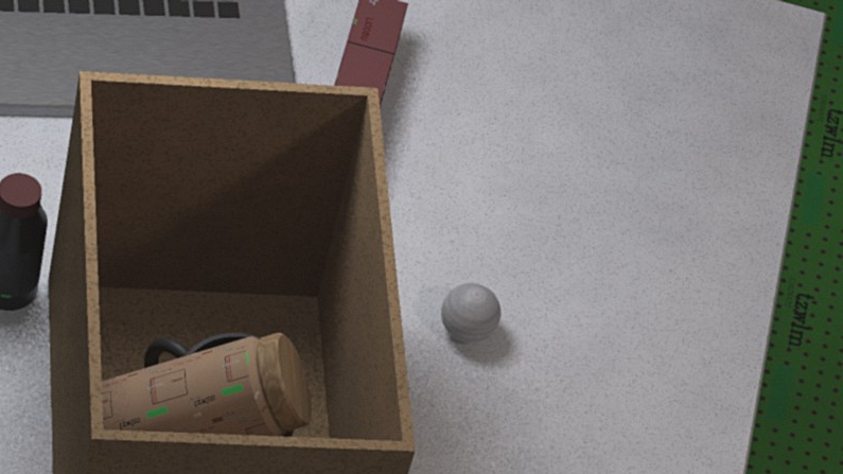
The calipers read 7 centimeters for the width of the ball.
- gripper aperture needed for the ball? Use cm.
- 7 centimeters
